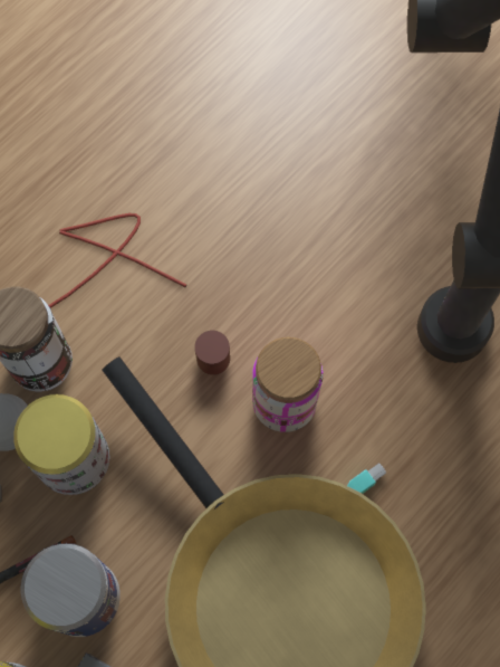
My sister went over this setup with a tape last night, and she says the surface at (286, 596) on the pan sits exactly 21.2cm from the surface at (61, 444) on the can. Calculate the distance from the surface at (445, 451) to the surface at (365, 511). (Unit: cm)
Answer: 9.2cm.
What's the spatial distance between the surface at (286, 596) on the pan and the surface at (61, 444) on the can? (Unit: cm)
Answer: 21.2cm.
